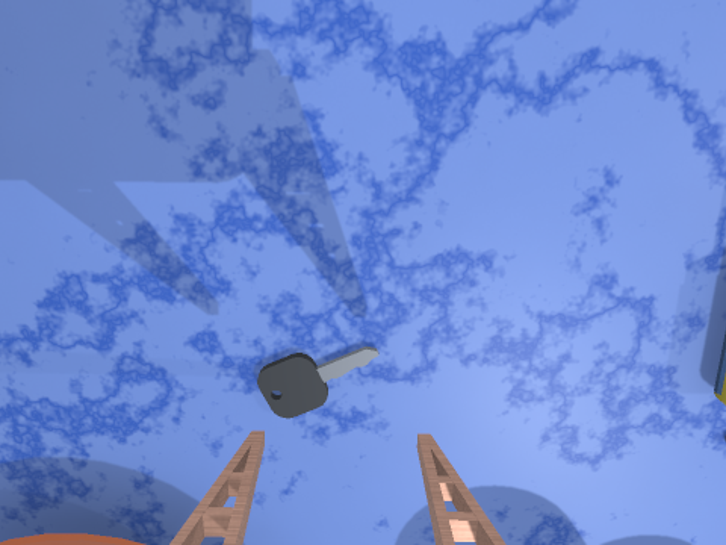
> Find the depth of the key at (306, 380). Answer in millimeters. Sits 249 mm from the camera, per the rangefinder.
249 mm
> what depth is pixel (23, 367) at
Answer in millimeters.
247 mm
